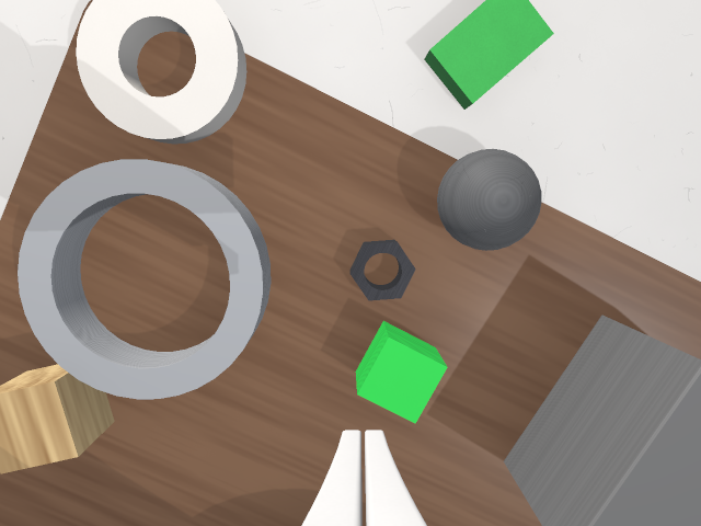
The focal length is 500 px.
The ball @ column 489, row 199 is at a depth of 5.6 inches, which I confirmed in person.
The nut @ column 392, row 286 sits 6.6 inches from the camera.
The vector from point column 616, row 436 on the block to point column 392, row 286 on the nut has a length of 3.1 inches.
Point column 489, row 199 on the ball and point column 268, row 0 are 3.8 inches apart.
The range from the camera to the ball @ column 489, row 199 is 5.6 inches.
